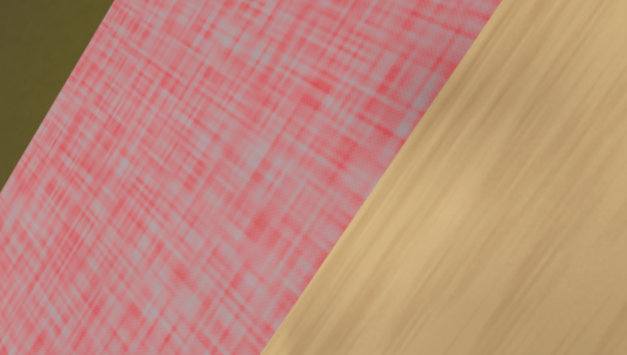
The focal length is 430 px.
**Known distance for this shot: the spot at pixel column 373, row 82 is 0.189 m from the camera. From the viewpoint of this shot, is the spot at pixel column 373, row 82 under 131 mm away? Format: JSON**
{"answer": false}

